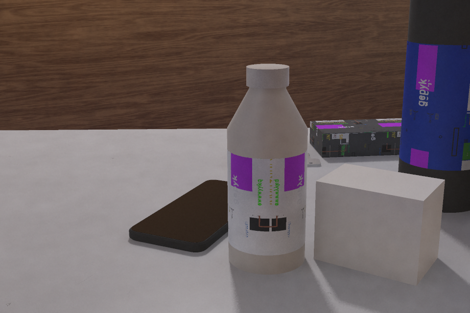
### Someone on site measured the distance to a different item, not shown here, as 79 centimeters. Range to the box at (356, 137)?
71 centimeters.

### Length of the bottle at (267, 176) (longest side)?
15 centimeters.

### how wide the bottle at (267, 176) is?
6 centimeters.

